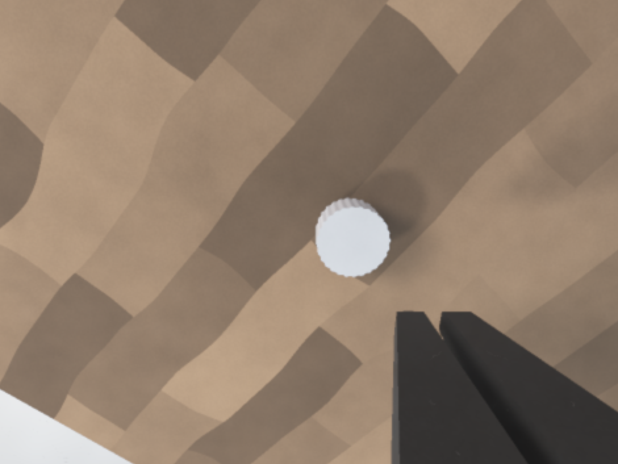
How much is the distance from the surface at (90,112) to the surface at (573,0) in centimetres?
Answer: roughly 17 centimeters
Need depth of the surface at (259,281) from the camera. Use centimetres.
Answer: roughly 15 centimeters
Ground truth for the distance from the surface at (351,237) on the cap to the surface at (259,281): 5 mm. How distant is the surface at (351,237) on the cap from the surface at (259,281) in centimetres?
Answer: It looks closer to 5 centimeters, so I'd double-check that 5 mm.
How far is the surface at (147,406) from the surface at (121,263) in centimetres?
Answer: roughly 8 centimeters
